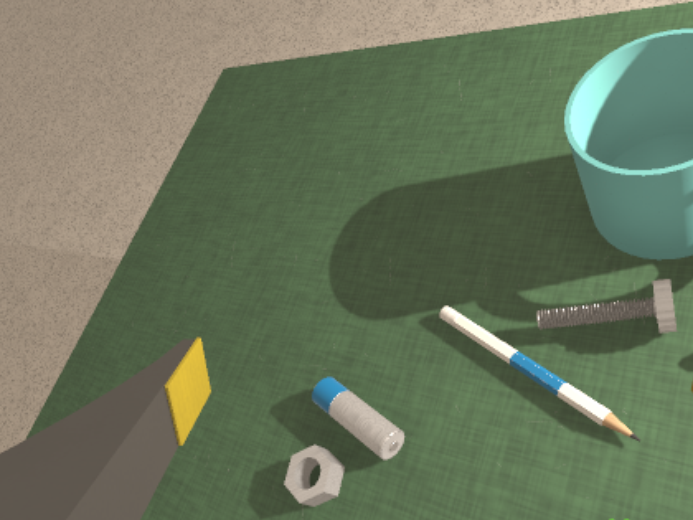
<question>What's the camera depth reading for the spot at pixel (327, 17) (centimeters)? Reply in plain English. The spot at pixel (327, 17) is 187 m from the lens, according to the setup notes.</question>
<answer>187 m can't be right. It looks like about 187 centimeters.</answer>
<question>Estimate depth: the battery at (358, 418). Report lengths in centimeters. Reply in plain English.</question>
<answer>35 centimeters.</answer>
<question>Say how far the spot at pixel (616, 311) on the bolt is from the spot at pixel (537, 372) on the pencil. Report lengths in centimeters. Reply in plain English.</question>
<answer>Somewhere around 6 centimeters.</answer>
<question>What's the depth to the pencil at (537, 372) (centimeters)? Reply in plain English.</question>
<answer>I'd say 32 centimeters.</answer>
